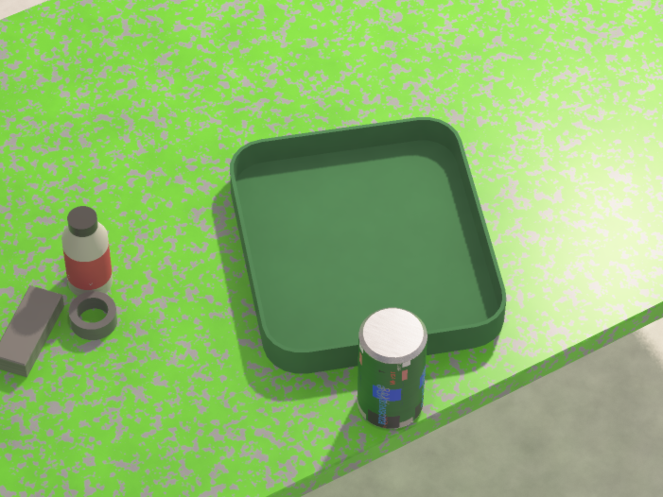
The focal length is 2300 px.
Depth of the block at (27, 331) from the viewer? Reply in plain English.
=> Roughly 2.33 meters from the viewpoint.
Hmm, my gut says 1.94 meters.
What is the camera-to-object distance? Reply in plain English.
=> The depth is 2.33 meters.
